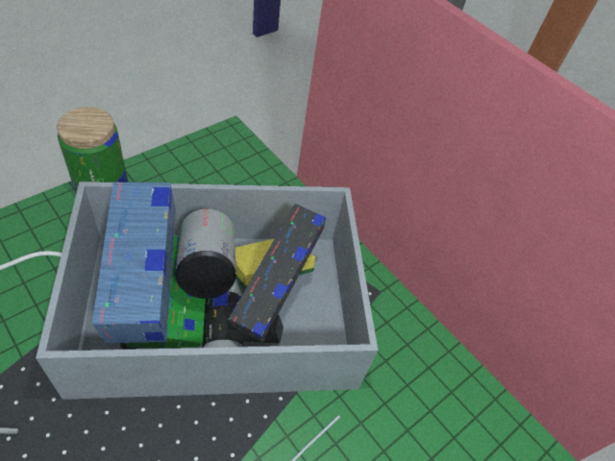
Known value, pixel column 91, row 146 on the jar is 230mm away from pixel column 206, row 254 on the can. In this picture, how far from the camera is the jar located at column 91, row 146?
653mm
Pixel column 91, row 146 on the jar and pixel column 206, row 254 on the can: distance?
230mm
